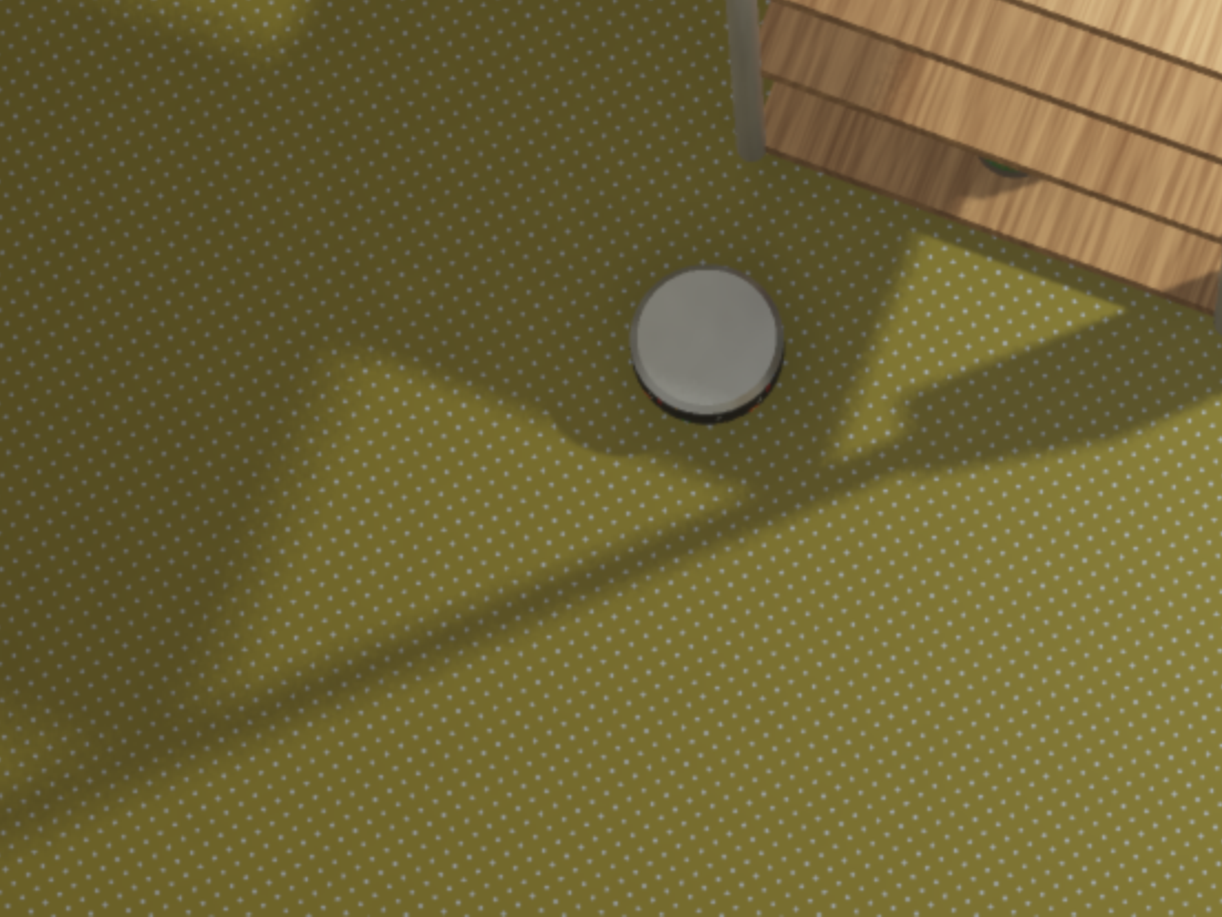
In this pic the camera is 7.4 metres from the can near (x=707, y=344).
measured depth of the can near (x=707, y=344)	7.4 metres
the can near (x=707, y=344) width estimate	0.1 metres
